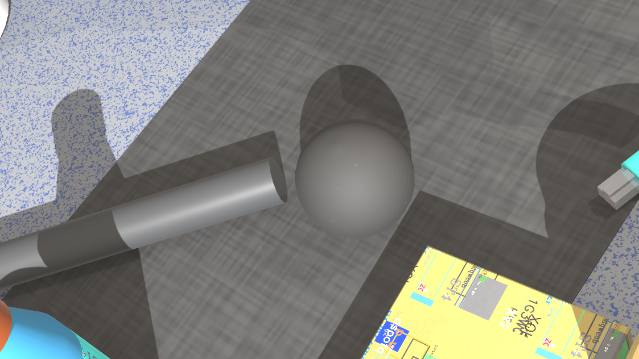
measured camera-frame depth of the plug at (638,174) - 16.8 inches
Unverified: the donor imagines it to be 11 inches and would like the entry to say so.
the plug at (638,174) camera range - 16.8 inches
